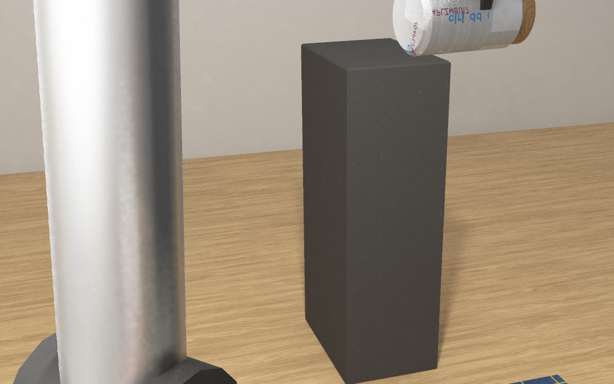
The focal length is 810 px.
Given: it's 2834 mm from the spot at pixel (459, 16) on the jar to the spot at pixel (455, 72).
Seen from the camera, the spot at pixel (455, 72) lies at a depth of 3481 mm.
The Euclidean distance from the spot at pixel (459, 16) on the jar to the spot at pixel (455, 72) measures 2834 mm.
